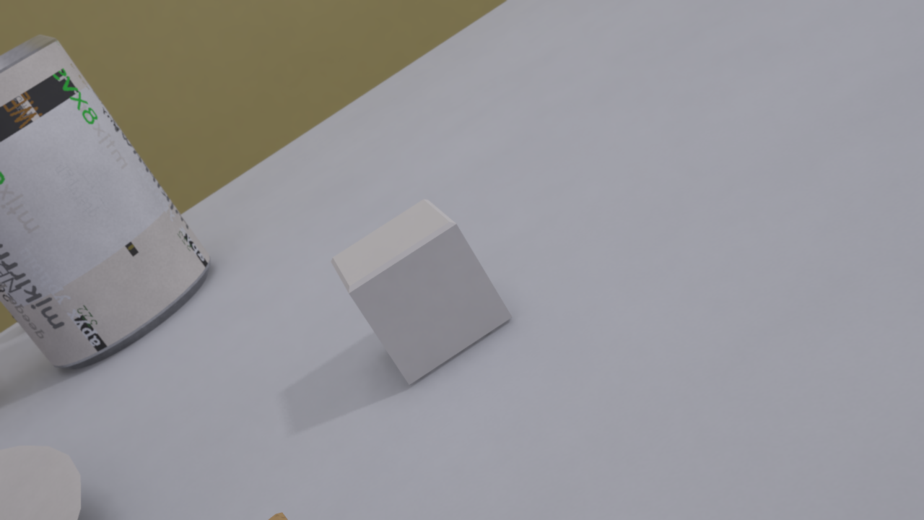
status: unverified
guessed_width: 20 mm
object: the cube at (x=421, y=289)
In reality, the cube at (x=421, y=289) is 28 mm wide.
